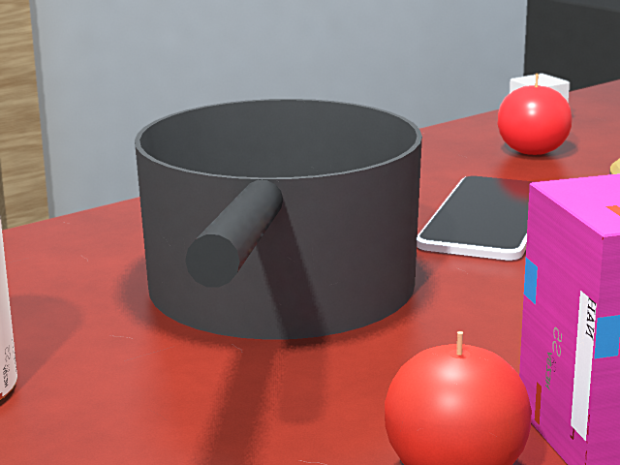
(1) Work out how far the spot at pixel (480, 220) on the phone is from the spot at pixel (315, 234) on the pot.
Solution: 21 cm
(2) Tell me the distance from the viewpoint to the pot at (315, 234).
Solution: 67 cm
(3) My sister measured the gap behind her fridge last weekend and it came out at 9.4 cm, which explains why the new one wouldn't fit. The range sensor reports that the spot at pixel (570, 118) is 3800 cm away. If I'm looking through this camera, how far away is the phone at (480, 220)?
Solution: 84 cm
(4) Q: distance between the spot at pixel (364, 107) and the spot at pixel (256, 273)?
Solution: 17 cm
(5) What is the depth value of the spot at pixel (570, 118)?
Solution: About 99 cm, going by the photo. Is 3800 cm a typo?
